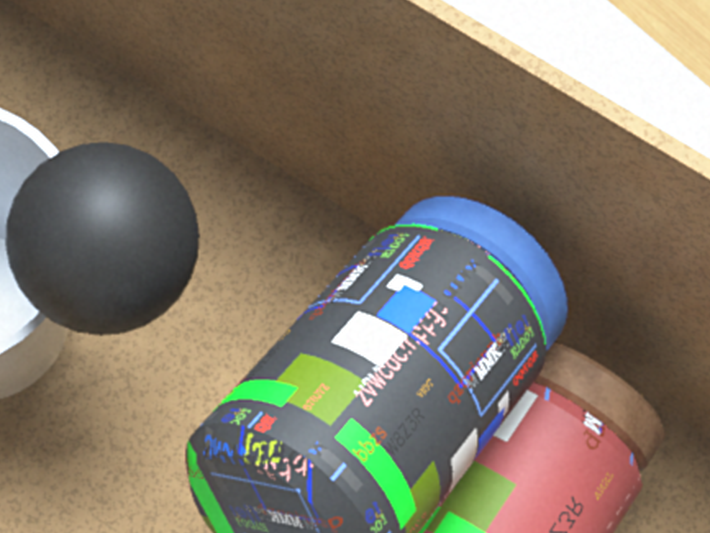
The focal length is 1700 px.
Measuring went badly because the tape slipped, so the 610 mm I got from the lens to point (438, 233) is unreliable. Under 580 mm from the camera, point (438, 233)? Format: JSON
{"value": true}
